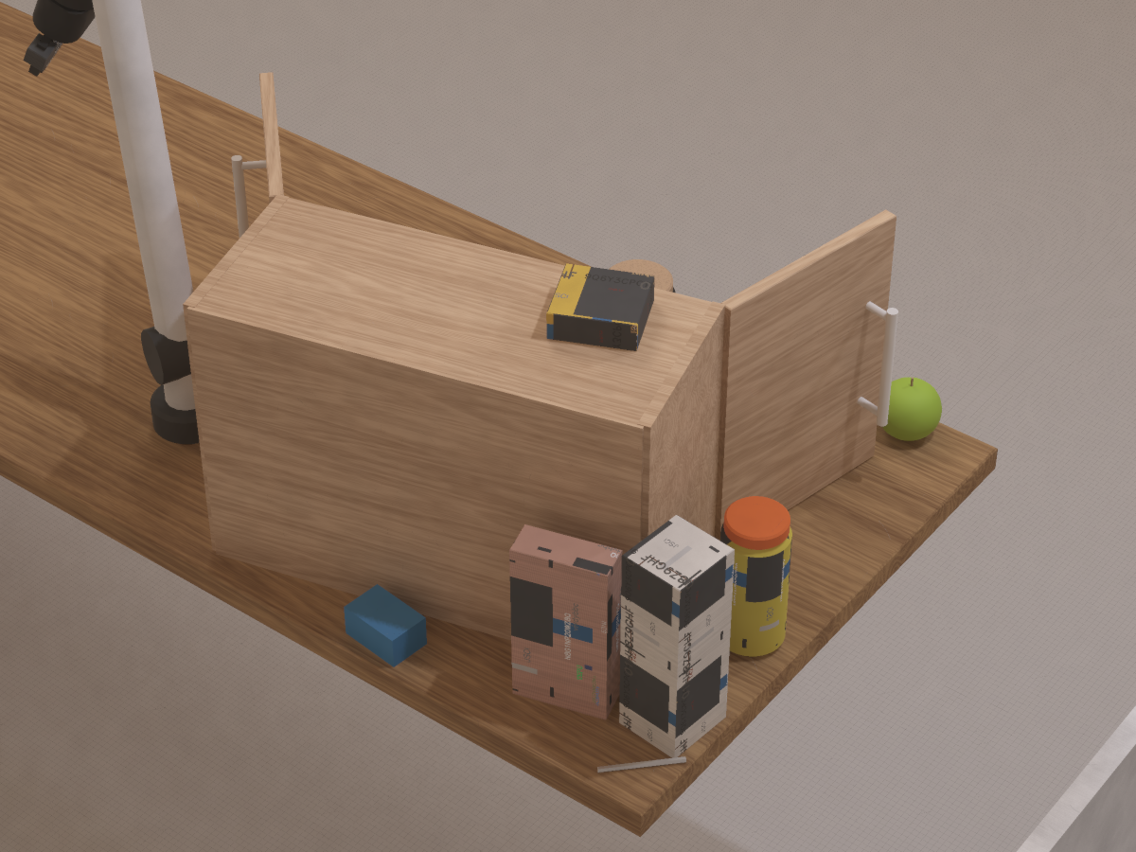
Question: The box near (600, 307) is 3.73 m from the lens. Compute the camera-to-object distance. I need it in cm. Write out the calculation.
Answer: Distance from the camera ≈ 373.0 cm (given)
So the depth is 373.0 cm.
